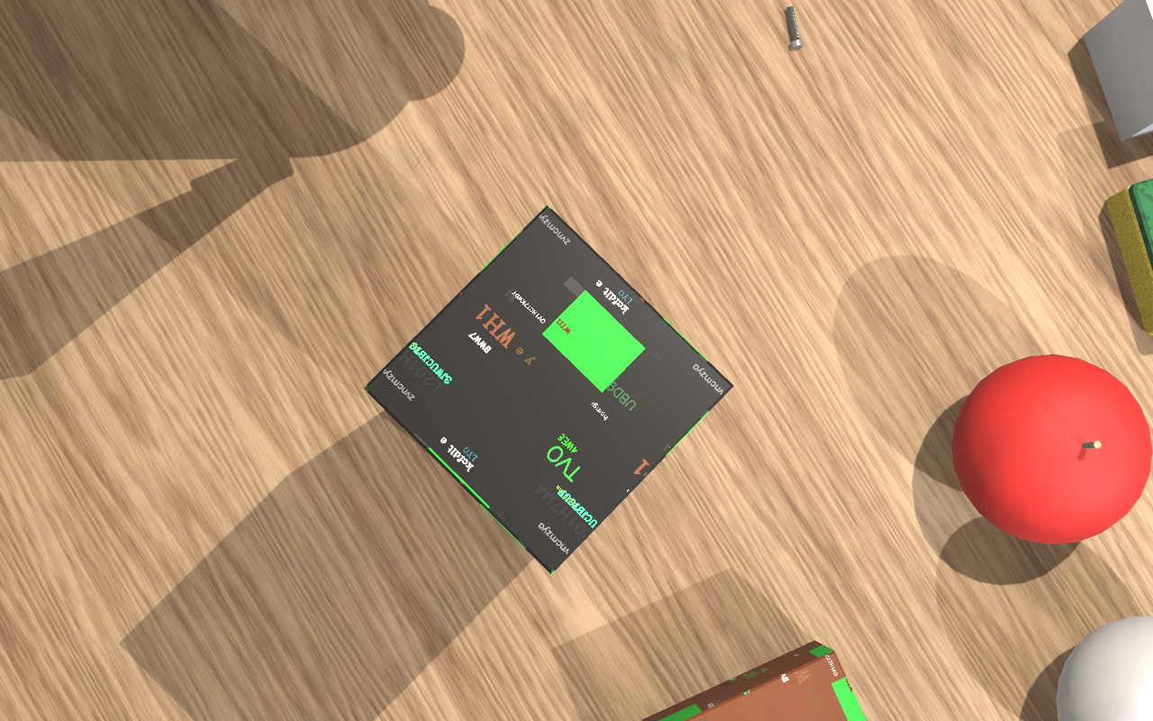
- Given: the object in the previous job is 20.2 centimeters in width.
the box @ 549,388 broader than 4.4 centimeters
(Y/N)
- Y
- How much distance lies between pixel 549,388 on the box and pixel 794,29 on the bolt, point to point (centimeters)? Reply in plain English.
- 26 centimeters
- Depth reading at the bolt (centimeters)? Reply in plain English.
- Around 54.1 centimeters.
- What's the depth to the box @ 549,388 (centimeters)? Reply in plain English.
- The depth is 34.4 centimeters.
